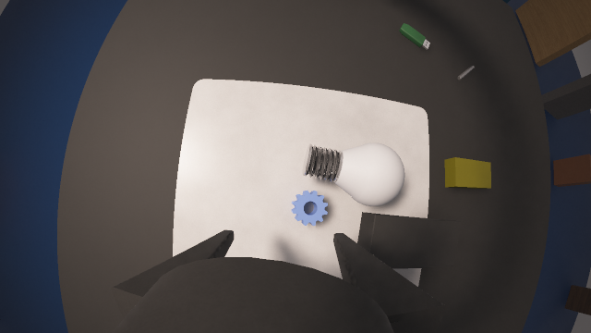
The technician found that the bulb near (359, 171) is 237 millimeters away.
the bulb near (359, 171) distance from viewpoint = 237 millimeters.
